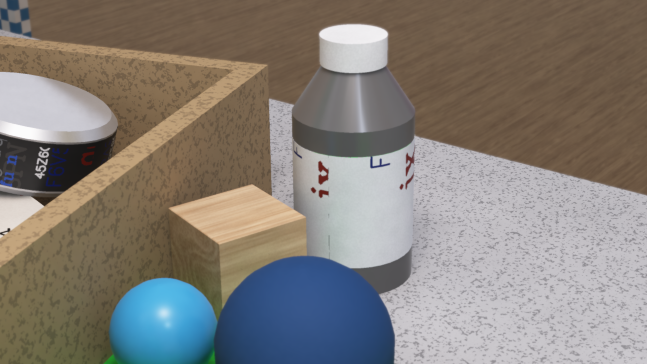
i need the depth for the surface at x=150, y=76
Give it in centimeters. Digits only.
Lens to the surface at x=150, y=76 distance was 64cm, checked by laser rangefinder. 64
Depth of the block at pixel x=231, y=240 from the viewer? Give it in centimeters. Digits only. 50
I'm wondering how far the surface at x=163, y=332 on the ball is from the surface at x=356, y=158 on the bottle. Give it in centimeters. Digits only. 12
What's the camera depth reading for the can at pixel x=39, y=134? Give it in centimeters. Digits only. 57
